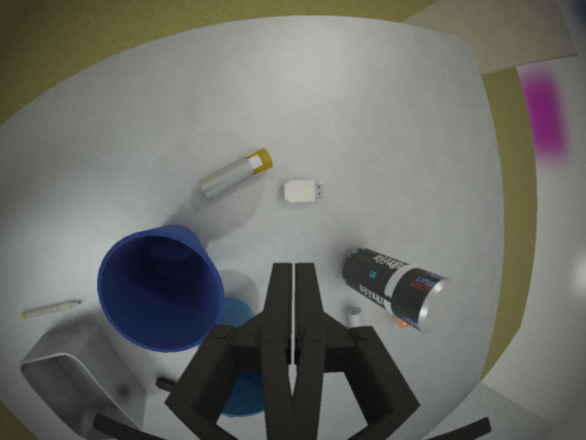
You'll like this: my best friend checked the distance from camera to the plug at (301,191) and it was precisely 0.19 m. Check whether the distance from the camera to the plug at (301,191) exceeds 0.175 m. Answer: yes
